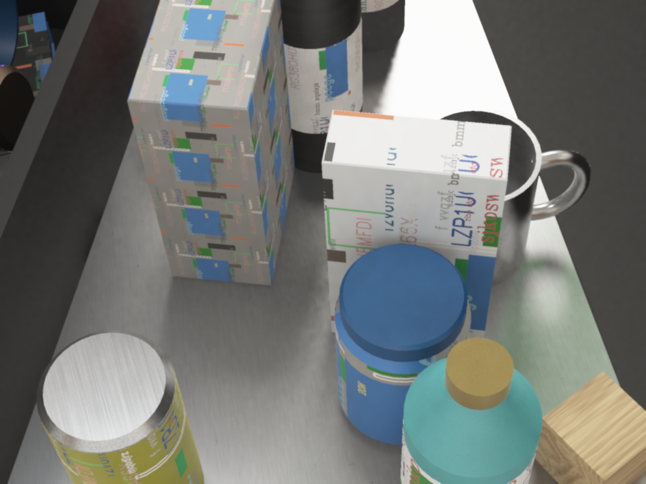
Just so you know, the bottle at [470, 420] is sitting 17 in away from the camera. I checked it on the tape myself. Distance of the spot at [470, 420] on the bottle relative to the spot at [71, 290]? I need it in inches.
10.1 in

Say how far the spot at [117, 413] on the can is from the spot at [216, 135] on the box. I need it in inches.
5.3 in

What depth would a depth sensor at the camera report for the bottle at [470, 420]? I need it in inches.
17 in

